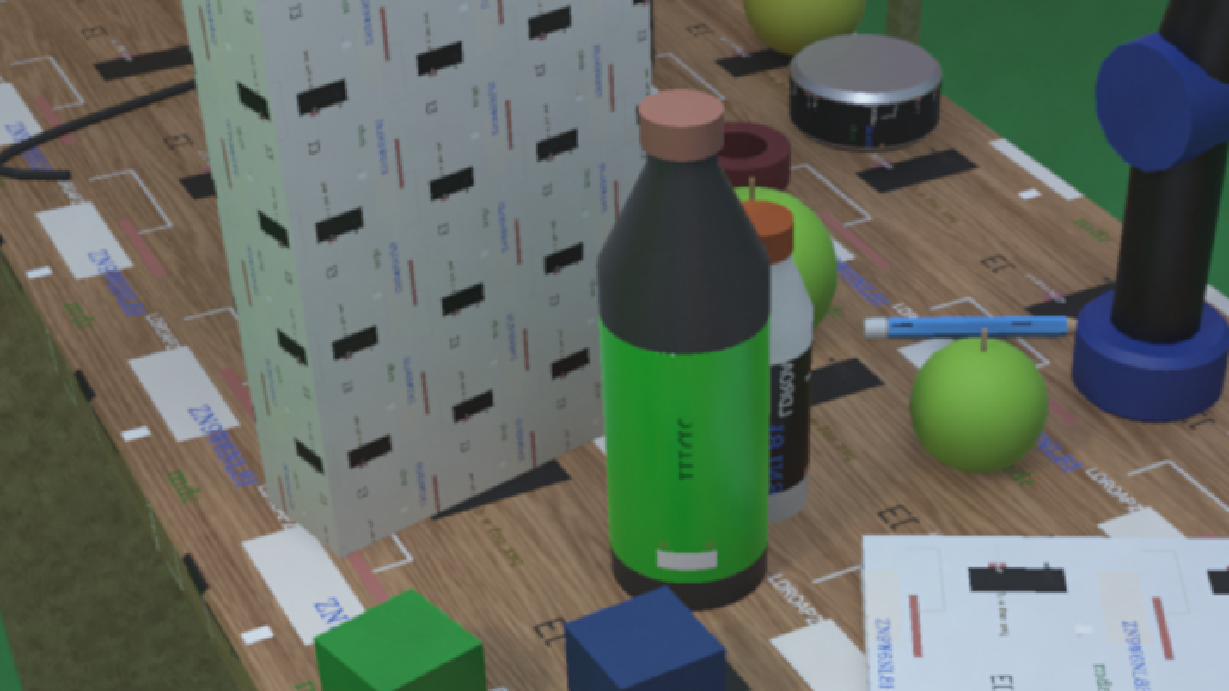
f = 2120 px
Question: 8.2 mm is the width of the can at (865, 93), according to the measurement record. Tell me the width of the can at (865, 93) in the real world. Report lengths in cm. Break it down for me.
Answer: 8.2 mm can't be right, so I'll go by the picture.
Distance ≈ 116.1 cm
Opposite edges: (789, 93), (939, 93)
Size in the image = 939 − 789 = 150 px
Actual size = distance × size in the image / focal length = 116.1 × 150 / 2120 = 8.2 cm
